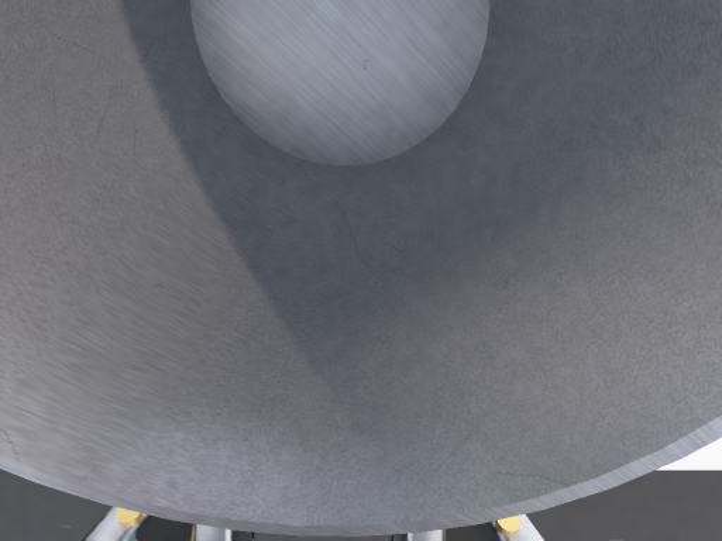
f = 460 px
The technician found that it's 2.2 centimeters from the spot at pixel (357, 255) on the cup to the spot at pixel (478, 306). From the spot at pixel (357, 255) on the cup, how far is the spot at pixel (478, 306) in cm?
2.2 centimeters, going by the figure you gave.

